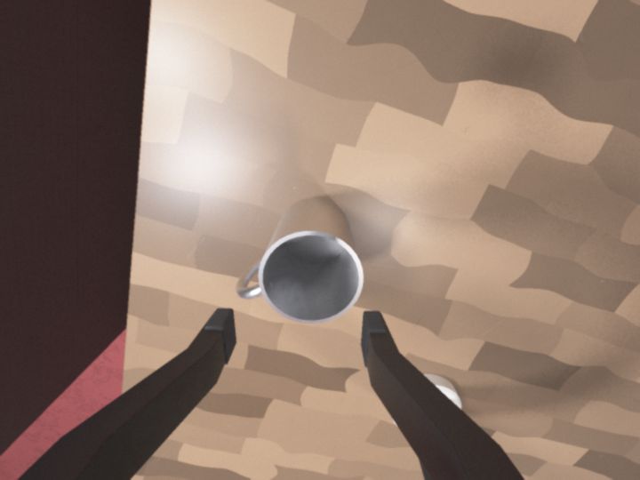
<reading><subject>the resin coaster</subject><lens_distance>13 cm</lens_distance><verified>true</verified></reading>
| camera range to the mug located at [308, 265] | 31 cm. |
